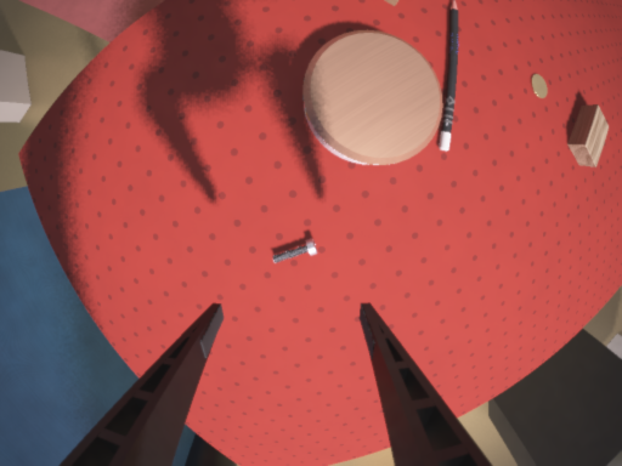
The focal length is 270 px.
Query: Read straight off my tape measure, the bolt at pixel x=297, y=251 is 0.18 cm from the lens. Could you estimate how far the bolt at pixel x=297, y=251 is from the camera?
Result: About 0.185 m, going by the photo. Is 0.18 cm a typo?
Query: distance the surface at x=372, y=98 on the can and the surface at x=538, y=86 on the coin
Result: It comes to 0.184 m.
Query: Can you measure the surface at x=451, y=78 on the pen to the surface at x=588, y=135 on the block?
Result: Roughly 0.162 m in a straight line.
